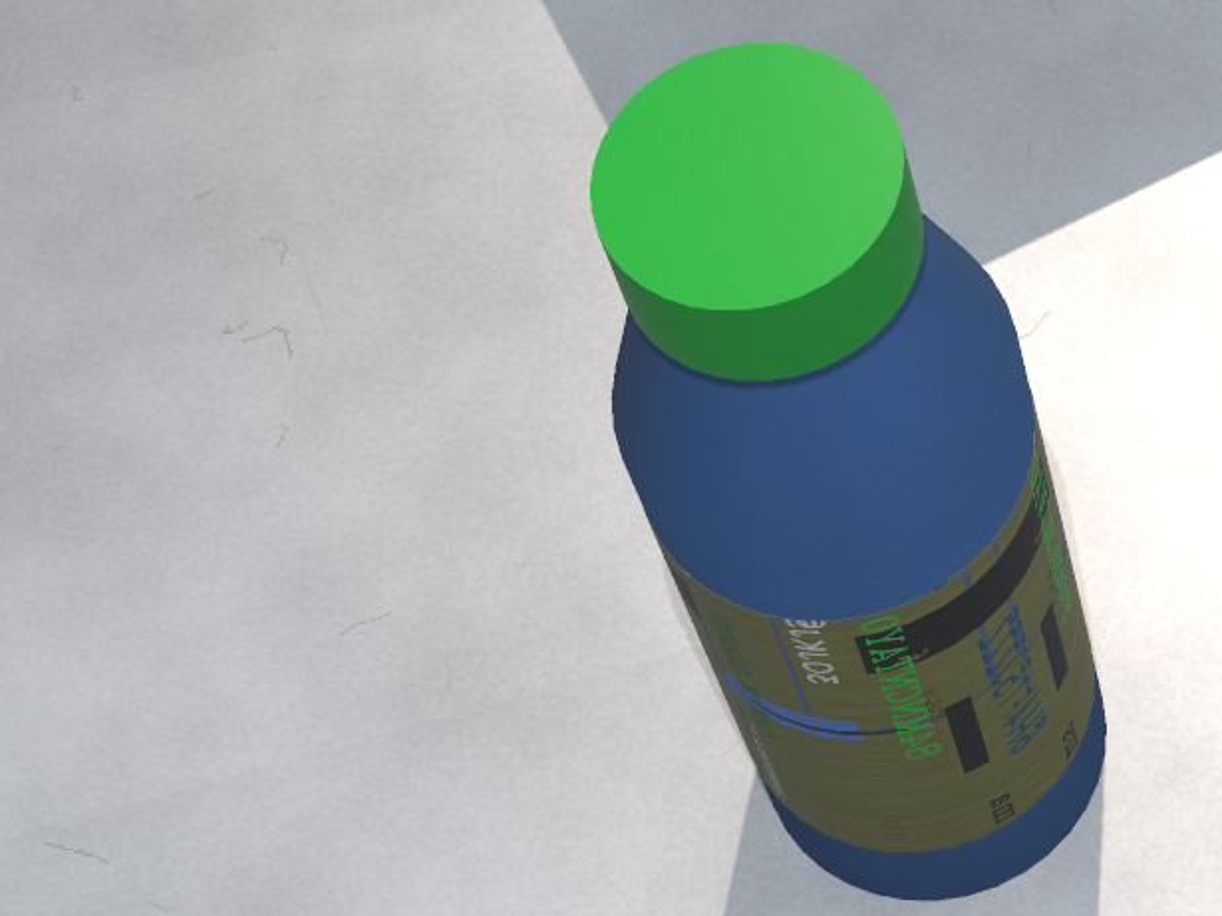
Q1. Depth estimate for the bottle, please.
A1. About 366 millimetres.

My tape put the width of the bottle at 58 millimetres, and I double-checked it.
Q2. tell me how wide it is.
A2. 58 millimetres.

